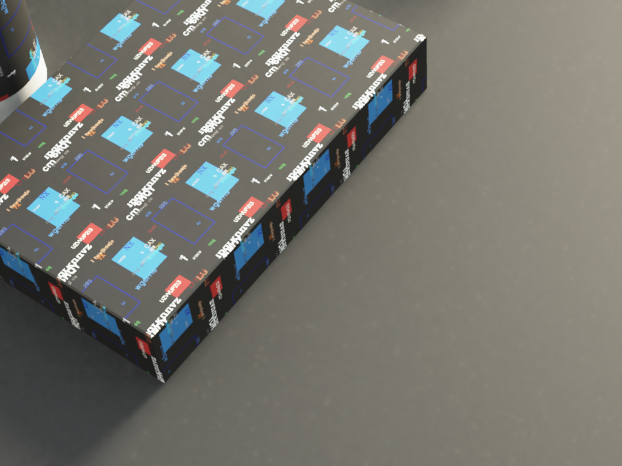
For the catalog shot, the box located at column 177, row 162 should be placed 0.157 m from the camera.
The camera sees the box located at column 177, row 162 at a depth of 0.641 m.
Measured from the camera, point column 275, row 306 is 0.636 m away.
